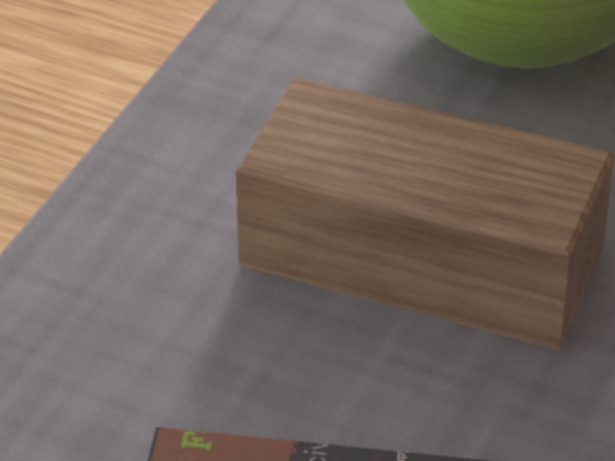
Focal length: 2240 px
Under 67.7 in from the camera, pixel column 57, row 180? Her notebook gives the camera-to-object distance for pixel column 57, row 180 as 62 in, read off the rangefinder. Yes.
